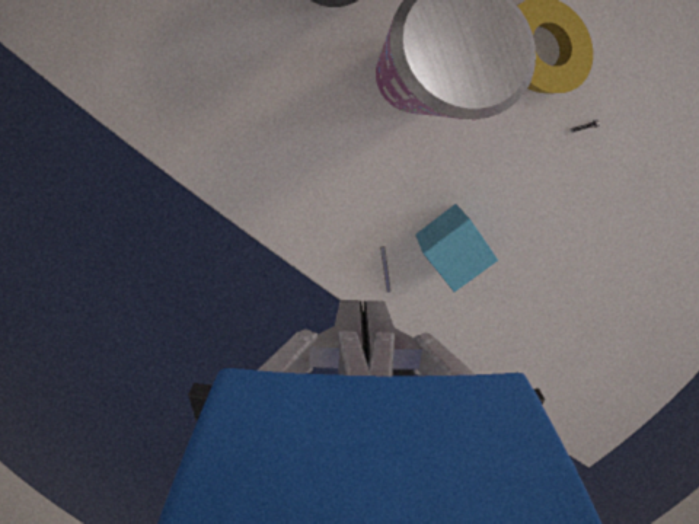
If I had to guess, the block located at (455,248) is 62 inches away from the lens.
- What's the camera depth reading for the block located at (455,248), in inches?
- 9.2 inches
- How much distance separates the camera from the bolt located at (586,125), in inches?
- 8.8 inches
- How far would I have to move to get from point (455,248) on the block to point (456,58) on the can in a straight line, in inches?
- 5.7 inches
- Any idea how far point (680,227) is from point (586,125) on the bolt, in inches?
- 6.5 inches
